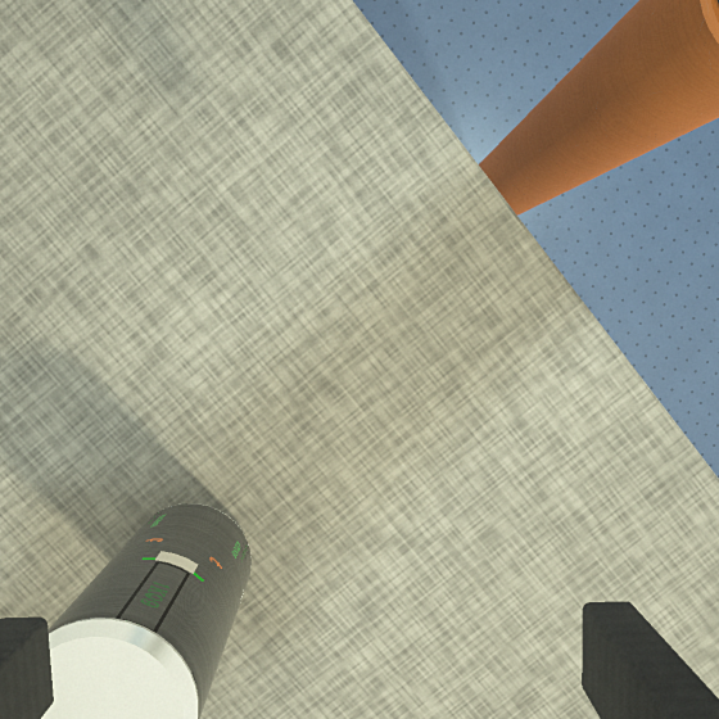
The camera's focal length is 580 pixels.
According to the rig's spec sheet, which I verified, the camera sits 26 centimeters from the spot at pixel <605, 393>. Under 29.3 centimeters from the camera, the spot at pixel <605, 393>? Yes.
